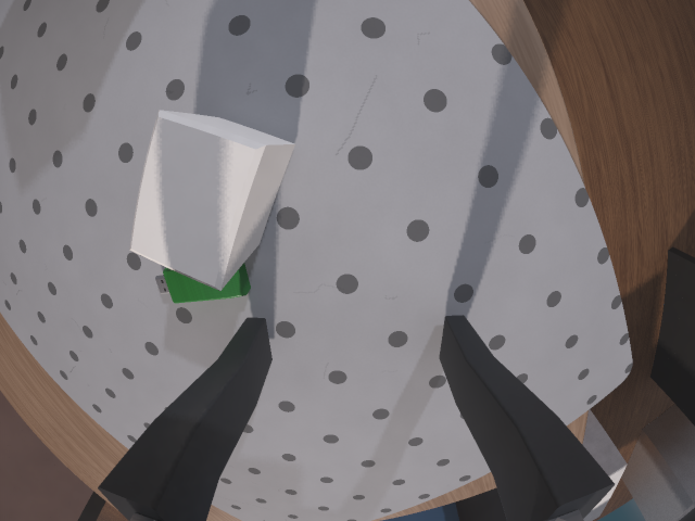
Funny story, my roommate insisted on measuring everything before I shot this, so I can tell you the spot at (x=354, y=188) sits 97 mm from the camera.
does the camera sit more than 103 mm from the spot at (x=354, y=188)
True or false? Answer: false
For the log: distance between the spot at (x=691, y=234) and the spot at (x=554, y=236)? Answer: 1512 mm
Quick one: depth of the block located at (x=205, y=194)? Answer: It's 61 mm away.
